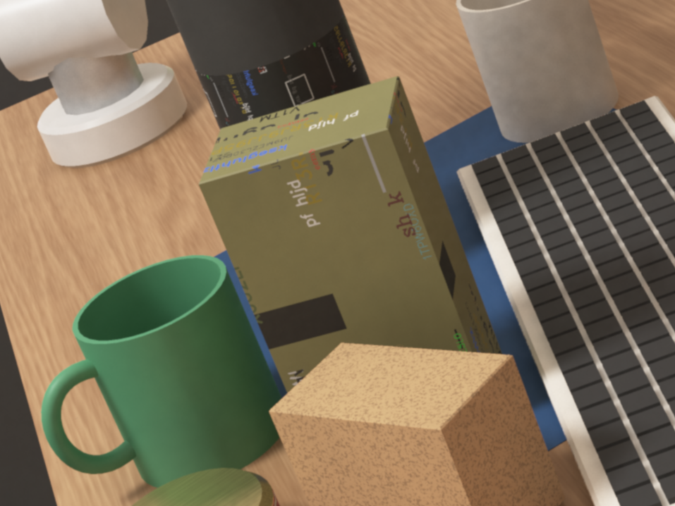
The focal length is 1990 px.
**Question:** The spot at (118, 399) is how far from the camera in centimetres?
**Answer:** 99.8

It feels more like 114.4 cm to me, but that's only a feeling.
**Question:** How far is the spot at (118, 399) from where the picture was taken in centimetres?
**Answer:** 99.8

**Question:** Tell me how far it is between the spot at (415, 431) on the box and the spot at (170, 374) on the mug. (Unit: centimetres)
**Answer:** 19.3

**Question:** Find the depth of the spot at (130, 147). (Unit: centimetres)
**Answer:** 149.1

